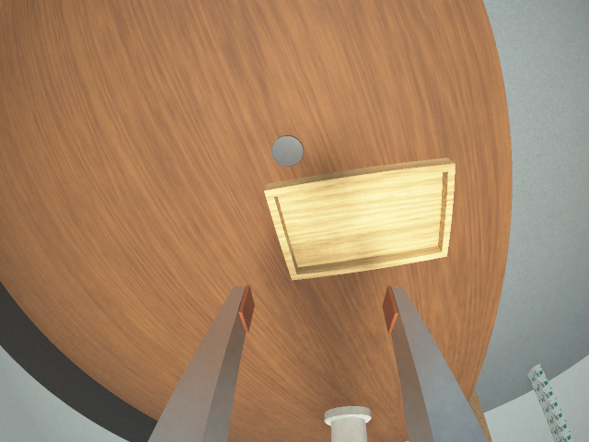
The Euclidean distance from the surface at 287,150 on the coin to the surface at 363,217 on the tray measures 71 mm.
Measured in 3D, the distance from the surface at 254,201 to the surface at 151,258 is 128 mm.
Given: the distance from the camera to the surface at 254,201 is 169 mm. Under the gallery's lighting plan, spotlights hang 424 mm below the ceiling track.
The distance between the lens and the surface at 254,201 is 169 mm.
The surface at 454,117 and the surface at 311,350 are 252 mm apart.
